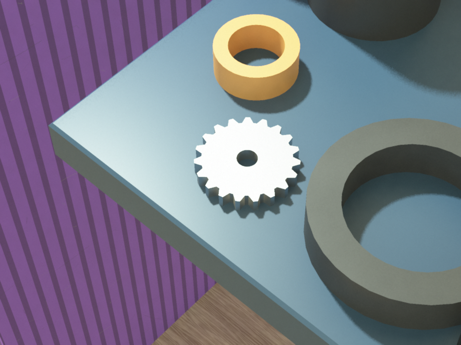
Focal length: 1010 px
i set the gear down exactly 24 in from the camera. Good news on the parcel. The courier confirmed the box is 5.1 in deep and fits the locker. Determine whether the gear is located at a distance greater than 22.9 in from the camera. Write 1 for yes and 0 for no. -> 1
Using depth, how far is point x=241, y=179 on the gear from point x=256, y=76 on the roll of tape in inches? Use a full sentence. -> The Euclidean distance from point x=241, y=179 on the gear to point x=256, y=76 on the roll of tape measures 2.9 in.
